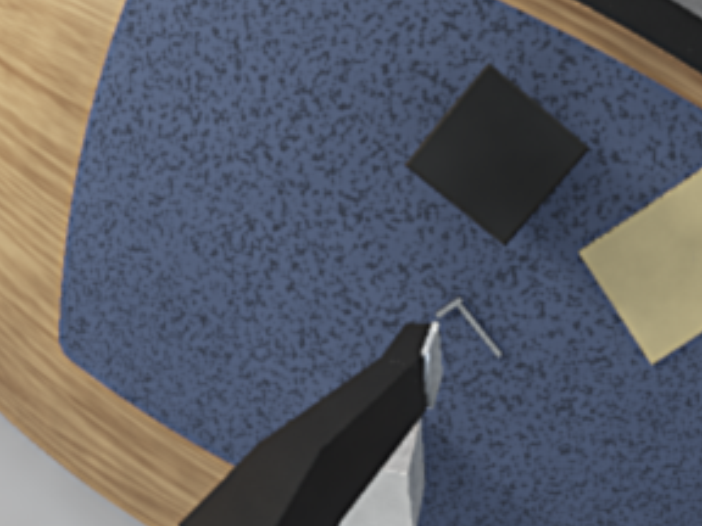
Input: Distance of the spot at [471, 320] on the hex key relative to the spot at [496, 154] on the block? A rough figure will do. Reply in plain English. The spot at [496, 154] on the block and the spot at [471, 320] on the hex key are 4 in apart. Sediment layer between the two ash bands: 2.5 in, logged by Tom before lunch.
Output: I get 4 in.
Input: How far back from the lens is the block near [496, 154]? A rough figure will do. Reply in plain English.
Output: The depth is 7 in.
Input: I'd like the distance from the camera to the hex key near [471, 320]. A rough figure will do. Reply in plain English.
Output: The depth is 10 in.
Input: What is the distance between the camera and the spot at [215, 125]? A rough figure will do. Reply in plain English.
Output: 11 in.
